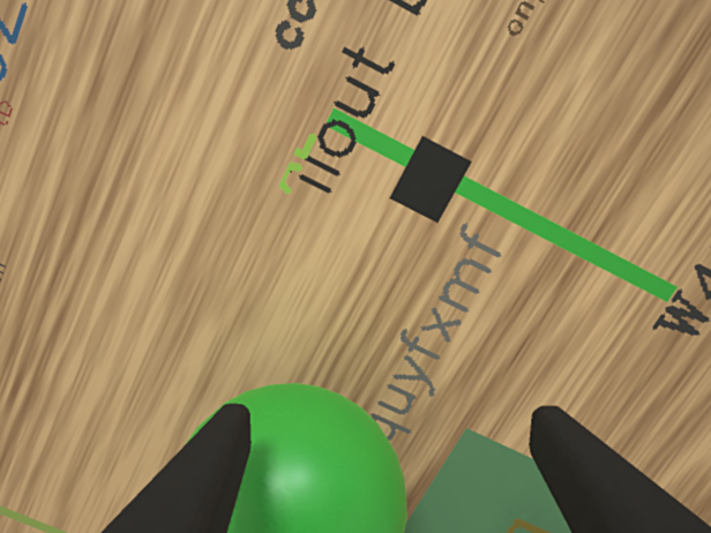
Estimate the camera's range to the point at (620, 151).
174mm
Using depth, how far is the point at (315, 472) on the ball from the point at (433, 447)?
70mm
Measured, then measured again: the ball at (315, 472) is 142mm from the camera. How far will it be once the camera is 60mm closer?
82mm
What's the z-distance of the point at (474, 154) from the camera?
174mm
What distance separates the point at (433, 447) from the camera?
201mm
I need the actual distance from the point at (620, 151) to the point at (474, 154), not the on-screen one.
42mm
